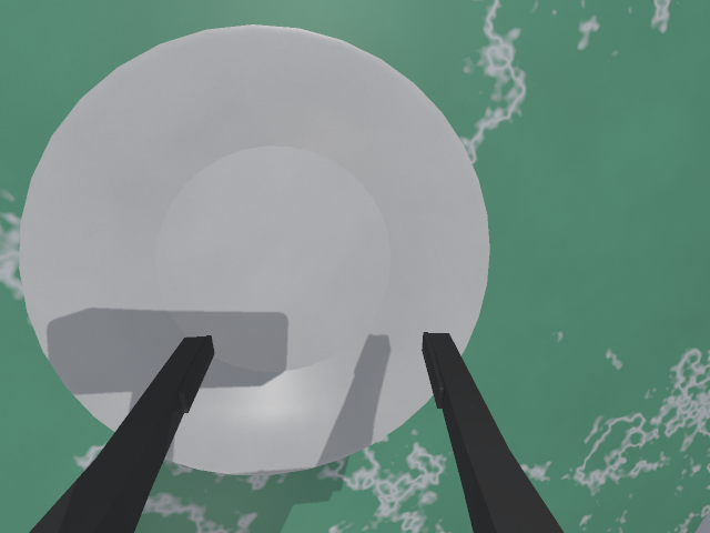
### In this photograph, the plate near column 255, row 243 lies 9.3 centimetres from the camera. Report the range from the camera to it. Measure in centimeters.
9.3 centimeters

